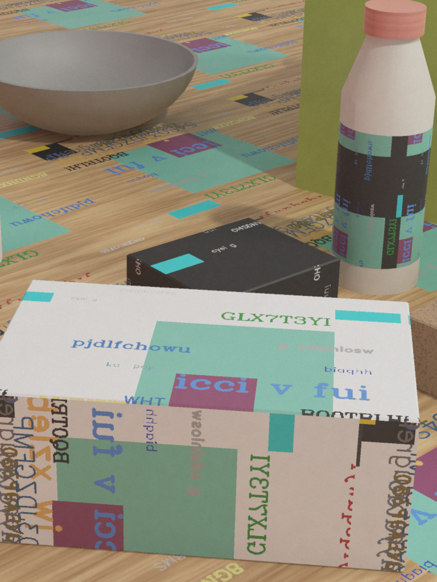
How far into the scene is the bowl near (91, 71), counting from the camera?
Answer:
around 97.1 cm
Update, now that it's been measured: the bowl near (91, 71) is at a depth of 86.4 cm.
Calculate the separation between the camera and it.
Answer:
86.4 cm
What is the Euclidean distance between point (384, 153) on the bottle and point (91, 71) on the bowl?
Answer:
around 34.6 cm
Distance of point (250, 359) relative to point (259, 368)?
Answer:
around 0.7 cm
